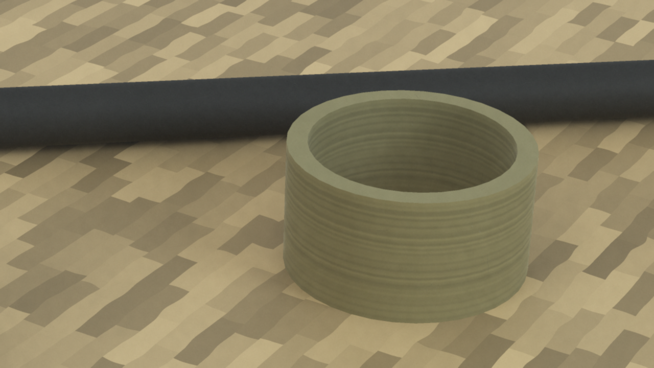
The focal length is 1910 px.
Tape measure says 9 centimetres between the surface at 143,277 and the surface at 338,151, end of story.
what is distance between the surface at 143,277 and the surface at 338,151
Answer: 9 centimetres
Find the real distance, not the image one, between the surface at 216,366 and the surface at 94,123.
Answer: about 16.5 centimetres
